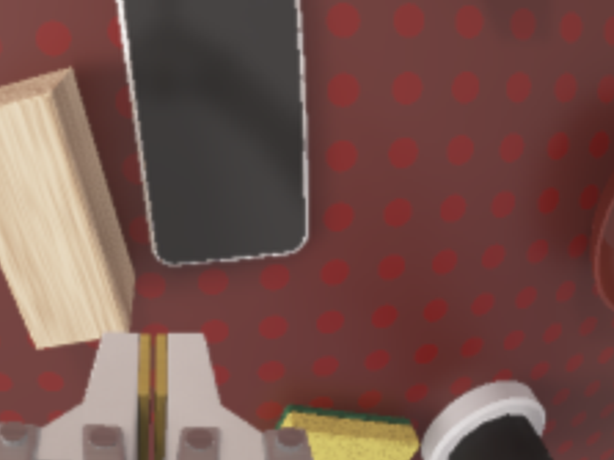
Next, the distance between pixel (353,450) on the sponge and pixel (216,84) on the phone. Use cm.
22.7cm
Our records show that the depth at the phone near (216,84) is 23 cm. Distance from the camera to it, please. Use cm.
23cm
